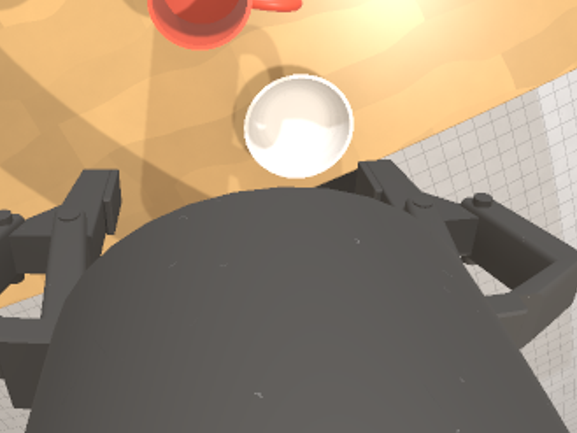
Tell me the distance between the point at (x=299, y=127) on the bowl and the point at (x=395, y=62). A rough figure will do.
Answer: 4 inches
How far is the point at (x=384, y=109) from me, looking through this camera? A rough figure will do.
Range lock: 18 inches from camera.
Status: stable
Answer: 18 inches
